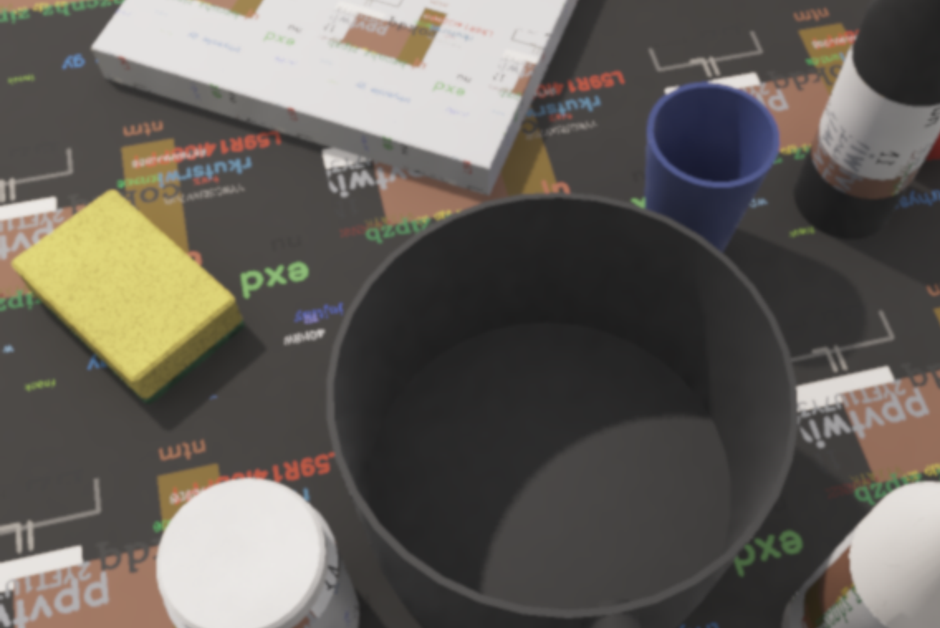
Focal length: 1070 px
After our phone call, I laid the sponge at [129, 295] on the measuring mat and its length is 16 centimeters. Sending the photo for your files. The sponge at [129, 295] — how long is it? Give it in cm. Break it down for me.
Physical span ≈ 16.0 cm (given)
So the length is 16.0 cm.
